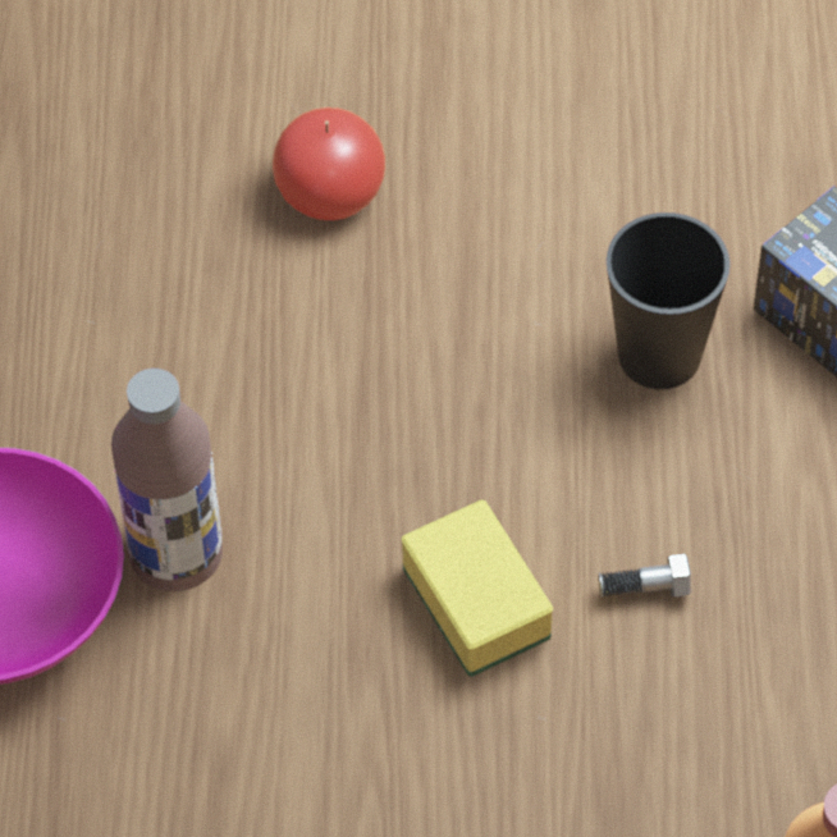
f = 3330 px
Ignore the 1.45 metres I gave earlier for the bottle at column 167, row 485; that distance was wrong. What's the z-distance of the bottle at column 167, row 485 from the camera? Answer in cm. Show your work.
Actual size: about 5.6 cm
Opposite edges: (118, 486), (212, 473)
Size in the image = sqrt((212 - 118)^2 + (486 - 473)^2) = 95 px
Distance from the camera = focal length * actual size / size in the image = 3330 * 5.6 / 95 = 196.3 cm
